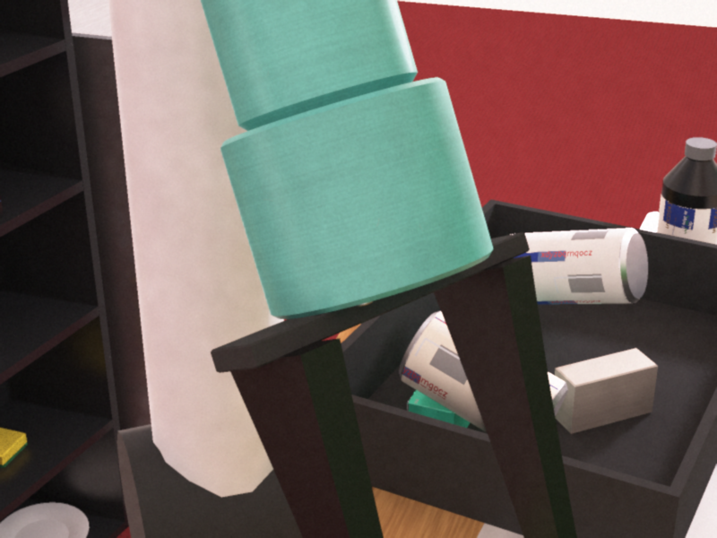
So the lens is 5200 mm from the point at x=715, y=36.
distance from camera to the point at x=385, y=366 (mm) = 1050
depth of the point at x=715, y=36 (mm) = 5200
